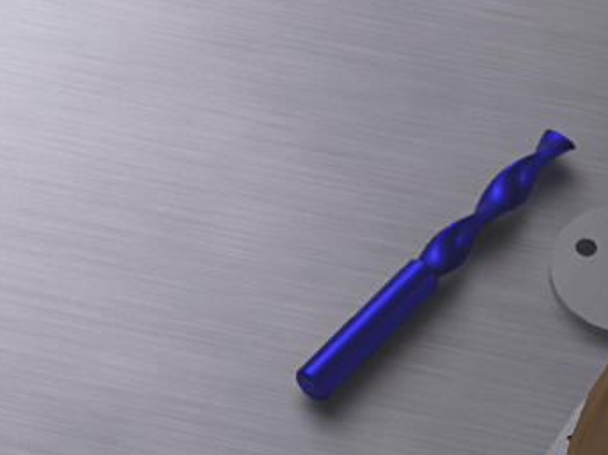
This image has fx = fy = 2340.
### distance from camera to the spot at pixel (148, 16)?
18.2 in

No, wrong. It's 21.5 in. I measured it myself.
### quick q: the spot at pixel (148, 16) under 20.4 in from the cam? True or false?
false

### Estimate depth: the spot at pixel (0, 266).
20 in

